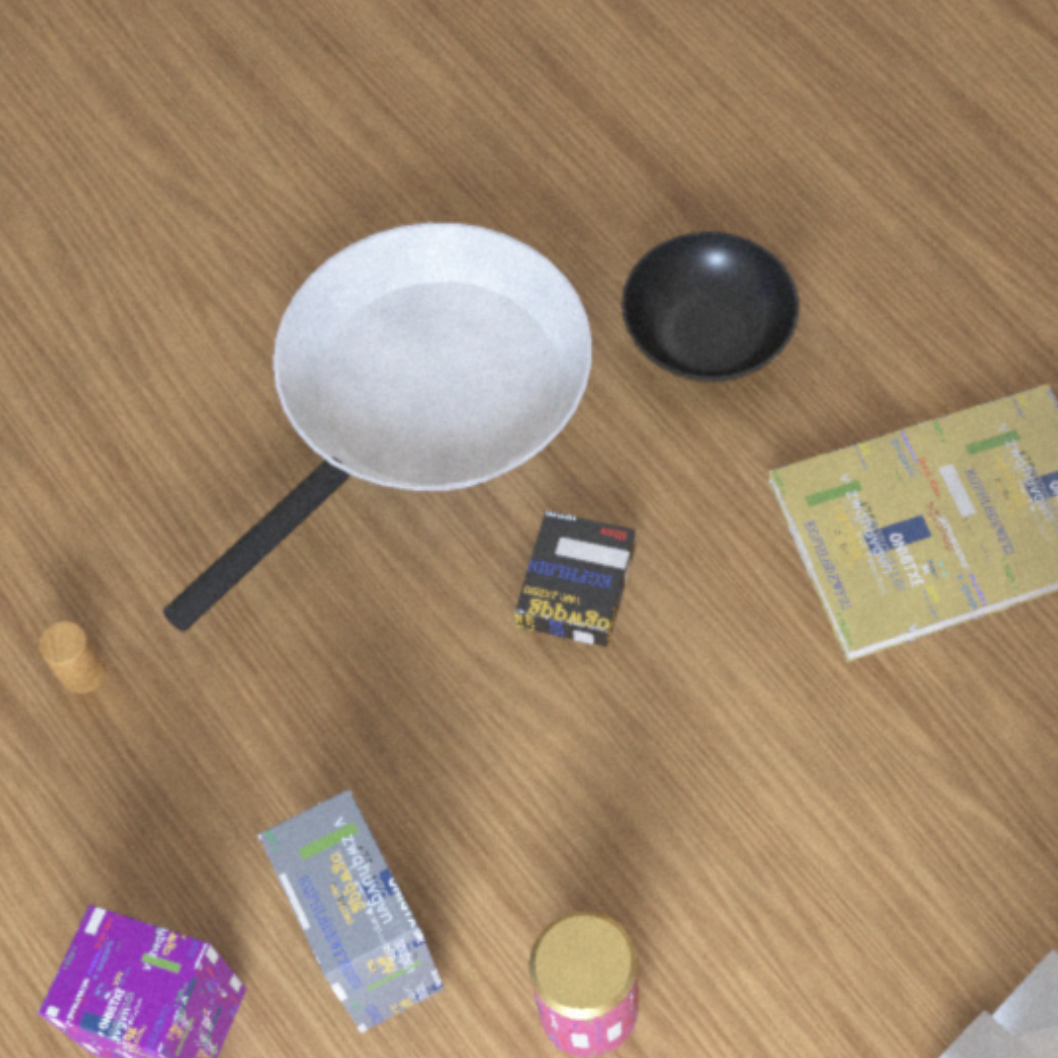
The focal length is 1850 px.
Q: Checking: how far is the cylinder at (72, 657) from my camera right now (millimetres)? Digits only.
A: 1276
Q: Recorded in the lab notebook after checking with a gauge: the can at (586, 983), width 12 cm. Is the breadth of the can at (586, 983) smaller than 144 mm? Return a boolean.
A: True
